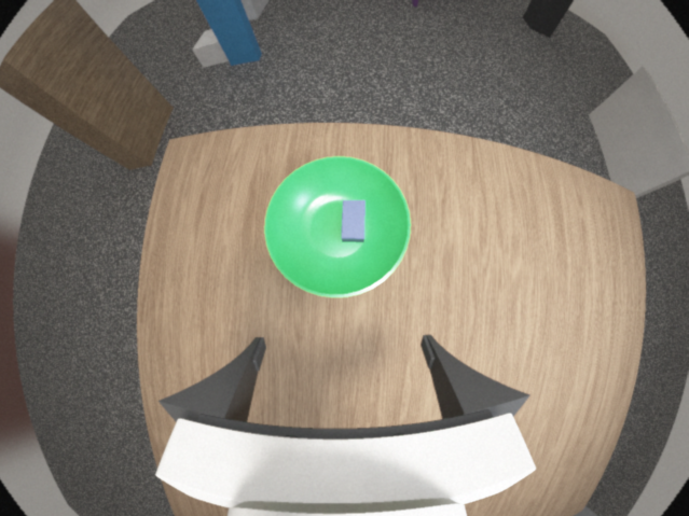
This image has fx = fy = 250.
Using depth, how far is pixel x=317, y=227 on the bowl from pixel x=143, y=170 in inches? about 63.2 inches
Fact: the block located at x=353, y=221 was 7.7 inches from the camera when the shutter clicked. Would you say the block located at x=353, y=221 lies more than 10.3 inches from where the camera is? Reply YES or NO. NO
